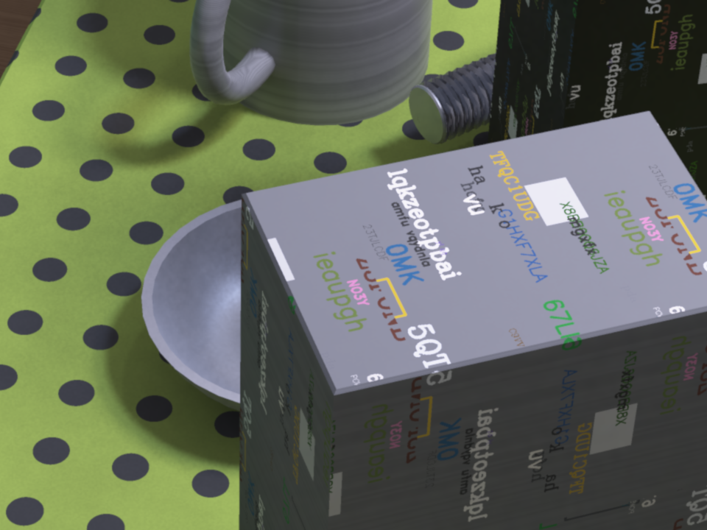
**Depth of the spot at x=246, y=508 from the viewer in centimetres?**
66.5

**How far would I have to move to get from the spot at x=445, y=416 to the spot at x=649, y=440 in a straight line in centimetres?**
5.5

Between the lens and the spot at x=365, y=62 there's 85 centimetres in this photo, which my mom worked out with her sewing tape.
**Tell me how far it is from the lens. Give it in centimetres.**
85

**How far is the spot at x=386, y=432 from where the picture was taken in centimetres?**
57.3

